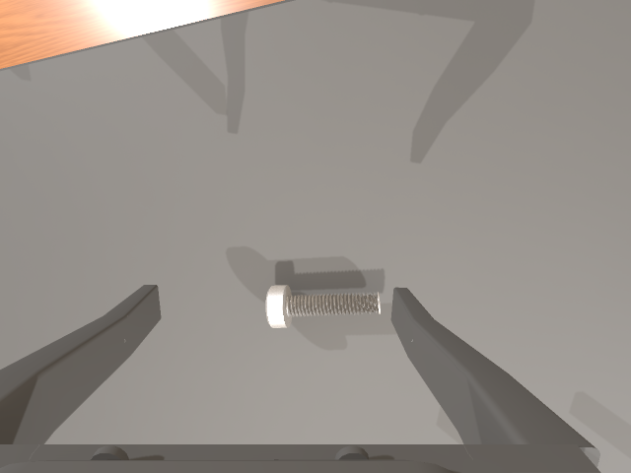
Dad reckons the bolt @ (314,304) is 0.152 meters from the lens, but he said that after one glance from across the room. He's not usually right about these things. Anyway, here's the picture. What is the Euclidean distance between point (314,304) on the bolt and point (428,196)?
Looks like 0.081 meters.
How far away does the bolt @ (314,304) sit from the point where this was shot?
Somewhere near 0.191 meters.
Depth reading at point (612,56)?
Roughly 0.162 meters from the viewpoint.
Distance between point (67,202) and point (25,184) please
Close to 0.029 meters.
